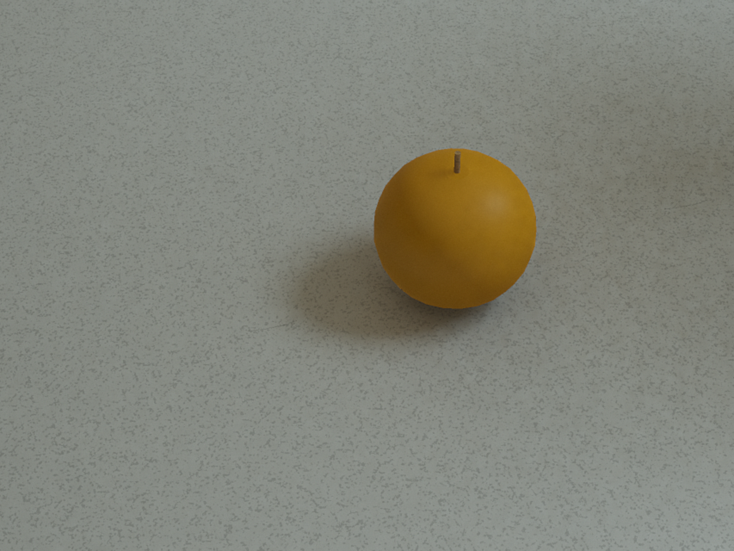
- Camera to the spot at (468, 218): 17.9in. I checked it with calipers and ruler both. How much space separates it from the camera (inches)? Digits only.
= 17.9
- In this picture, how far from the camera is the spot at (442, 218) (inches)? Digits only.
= 17.9
